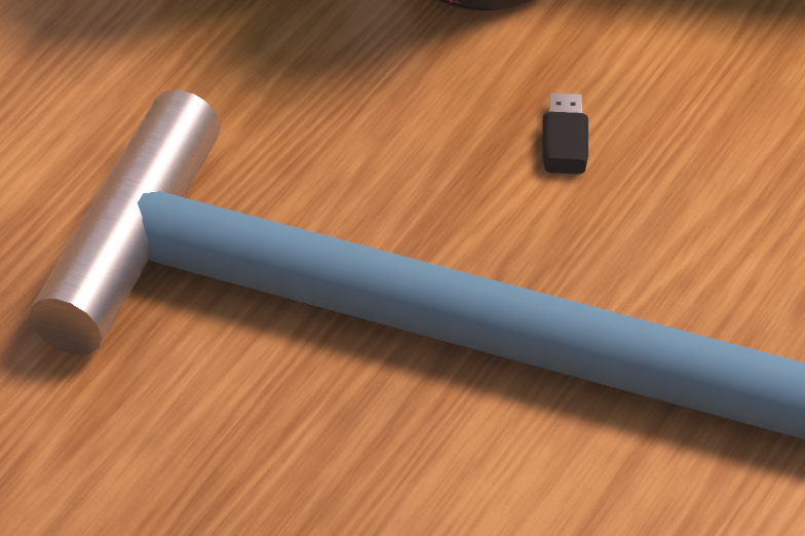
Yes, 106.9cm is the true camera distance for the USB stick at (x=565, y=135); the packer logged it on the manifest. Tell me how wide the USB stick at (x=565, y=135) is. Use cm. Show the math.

Depth = 106.9 cm (your figure)
Edges: (542, 133), (587, 133)
Apparent size = 587 − 542 = 45 px
Focal length ≈ 2770 px
Actual size = depth × apparent size ÷ focal length = 106.9 × 45 ÷ 2770 = 1.7 cm
